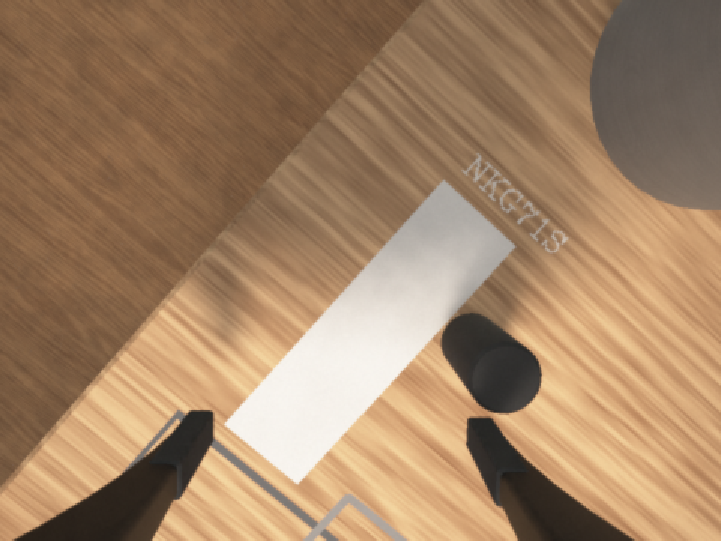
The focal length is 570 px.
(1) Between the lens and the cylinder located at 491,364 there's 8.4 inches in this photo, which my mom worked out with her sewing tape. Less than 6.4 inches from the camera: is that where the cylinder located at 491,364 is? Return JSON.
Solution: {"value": false}
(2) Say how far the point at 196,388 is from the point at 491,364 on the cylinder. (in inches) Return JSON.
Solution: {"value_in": 5.5}
